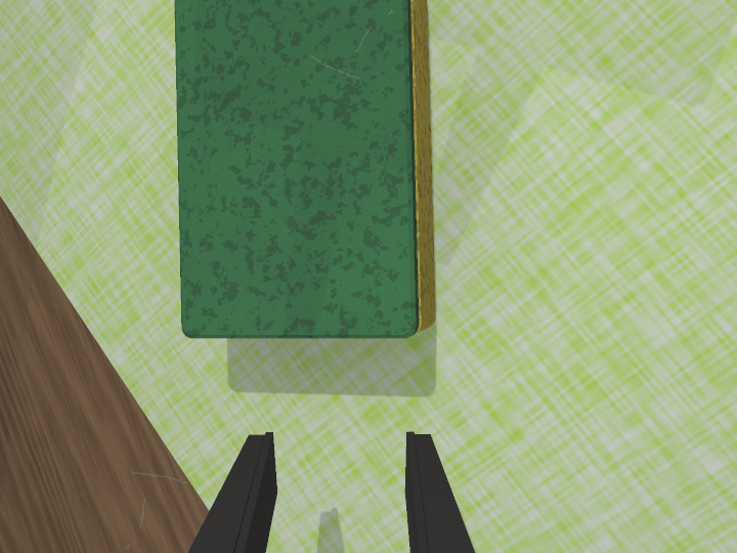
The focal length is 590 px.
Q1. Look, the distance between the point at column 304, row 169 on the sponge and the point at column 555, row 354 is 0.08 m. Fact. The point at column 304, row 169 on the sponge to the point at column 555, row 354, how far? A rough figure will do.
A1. 0.08 m

